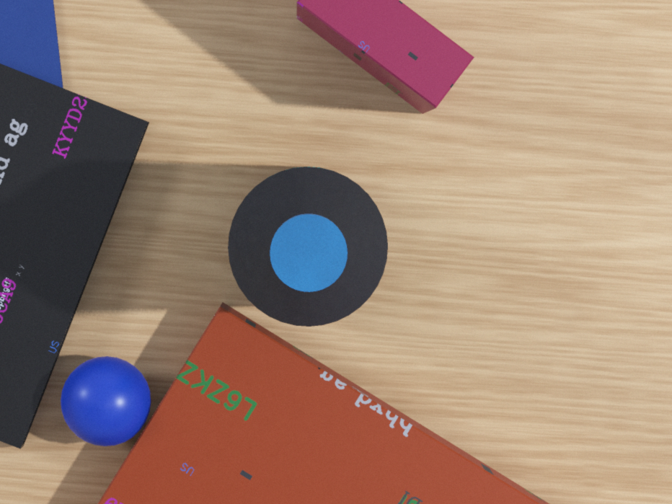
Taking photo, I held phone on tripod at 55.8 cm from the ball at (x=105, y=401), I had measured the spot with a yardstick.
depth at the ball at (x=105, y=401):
55.8 cm
